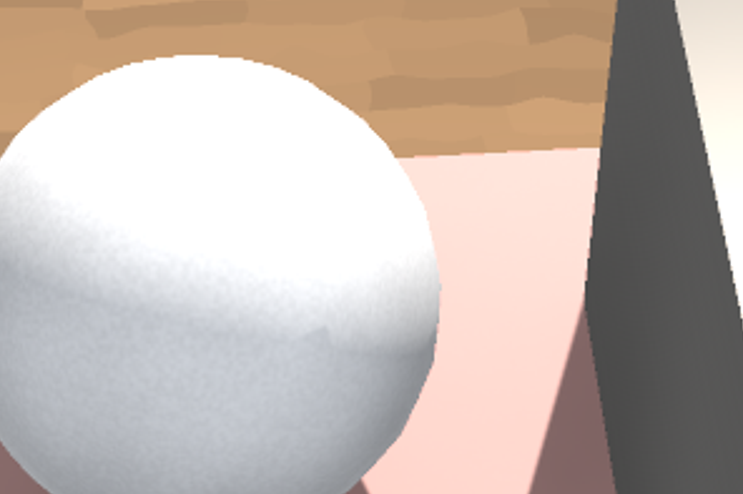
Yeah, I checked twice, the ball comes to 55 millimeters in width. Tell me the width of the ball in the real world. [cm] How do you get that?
Actual size ≈ 5.5 cm (from the question)
So the width is 5.5 cm.
